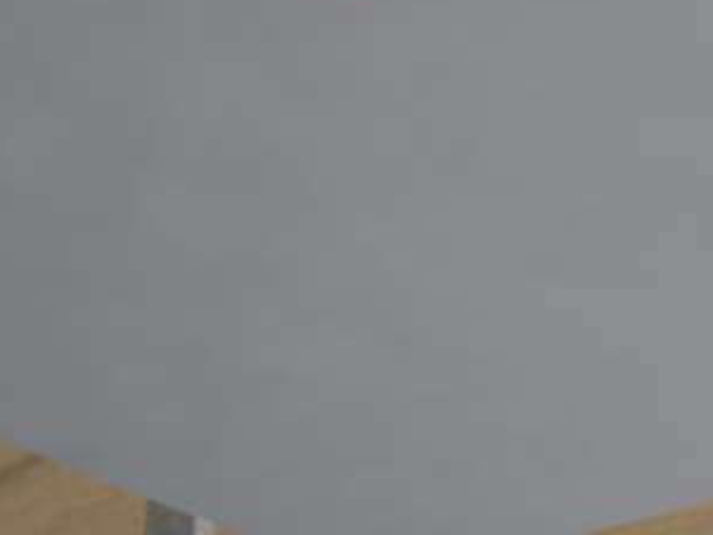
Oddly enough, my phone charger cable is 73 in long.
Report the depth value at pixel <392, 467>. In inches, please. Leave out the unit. 29
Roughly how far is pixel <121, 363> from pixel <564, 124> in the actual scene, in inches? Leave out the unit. 12.4
